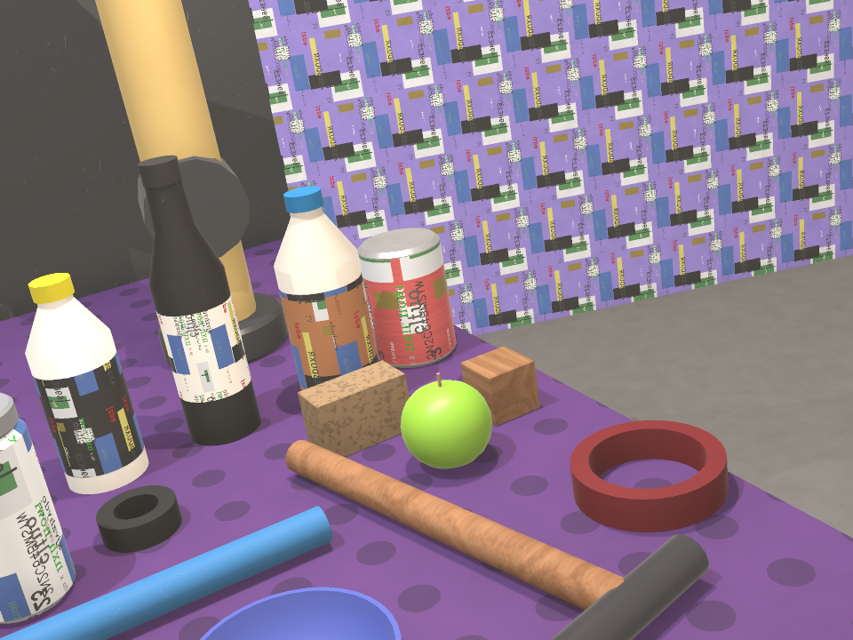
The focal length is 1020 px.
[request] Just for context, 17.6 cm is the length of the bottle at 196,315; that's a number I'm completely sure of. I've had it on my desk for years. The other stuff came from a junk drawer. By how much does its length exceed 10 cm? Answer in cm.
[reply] 7.6 cm
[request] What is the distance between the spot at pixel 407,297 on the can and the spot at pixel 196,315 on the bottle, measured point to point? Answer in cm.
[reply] 14.1 cm
